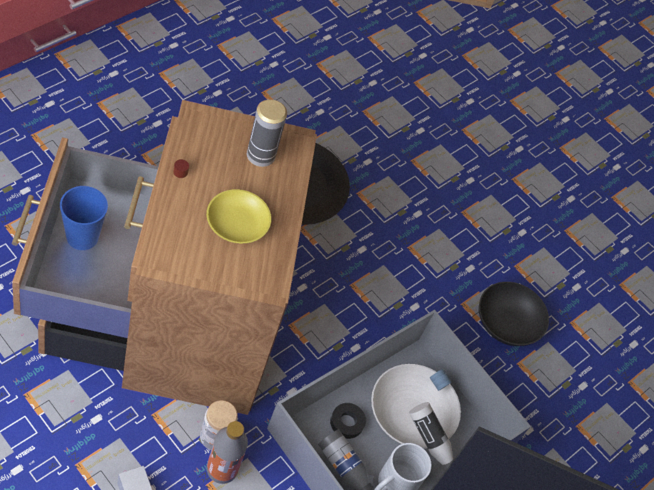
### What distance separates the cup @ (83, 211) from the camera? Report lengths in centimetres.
221 centimeters

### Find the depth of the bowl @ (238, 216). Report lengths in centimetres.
198 centimeters

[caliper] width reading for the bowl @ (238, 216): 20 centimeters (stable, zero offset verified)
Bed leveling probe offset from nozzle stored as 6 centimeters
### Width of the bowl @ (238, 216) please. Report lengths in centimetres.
20 centimeters

